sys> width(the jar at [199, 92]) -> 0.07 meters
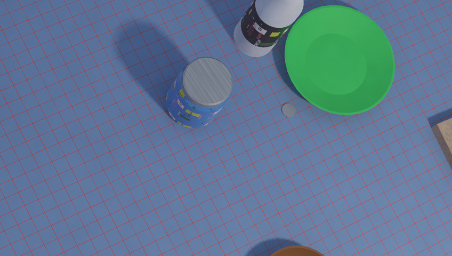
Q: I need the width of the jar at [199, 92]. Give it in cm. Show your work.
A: Physical size = 7.0 cm (given)
So the width is 7.0 cm.
